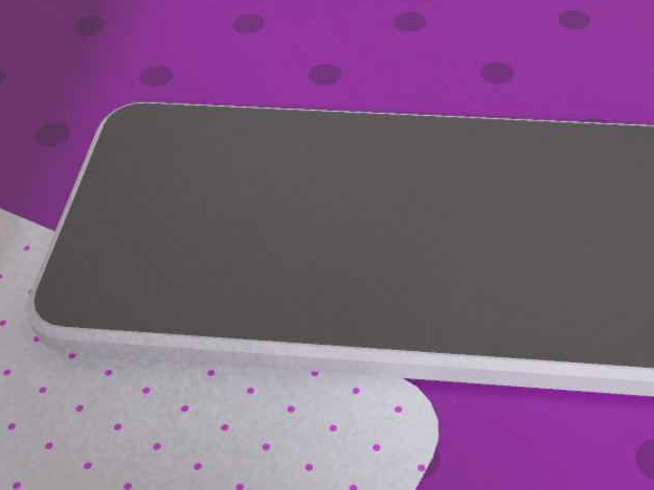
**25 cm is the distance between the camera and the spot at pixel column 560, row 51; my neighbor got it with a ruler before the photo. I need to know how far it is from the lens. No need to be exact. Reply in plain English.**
The depth is 25 cm.

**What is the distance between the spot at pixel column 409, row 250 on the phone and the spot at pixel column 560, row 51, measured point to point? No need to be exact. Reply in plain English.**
Straight line: 9 cm.

